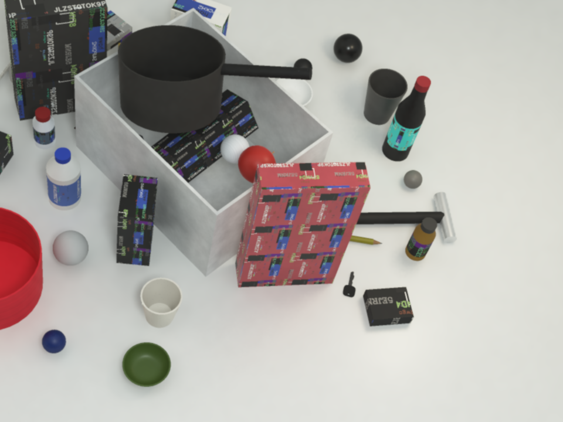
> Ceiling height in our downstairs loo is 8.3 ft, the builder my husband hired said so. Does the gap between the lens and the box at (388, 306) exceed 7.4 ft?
Nope.
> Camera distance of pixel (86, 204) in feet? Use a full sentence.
The z-distance from the camera to pixel (86, 204) is 6.6 ft.
